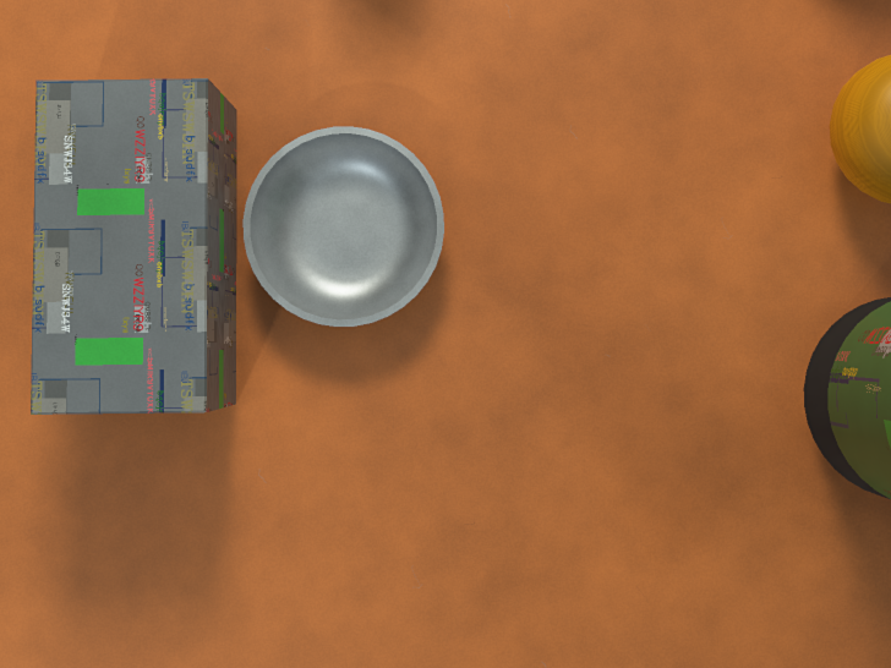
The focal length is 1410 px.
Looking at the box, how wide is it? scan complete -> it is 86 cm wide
Roughly 86 mm. The 86 cm figure must have the wrong number or unit.
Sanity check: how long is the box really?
about 129 mm
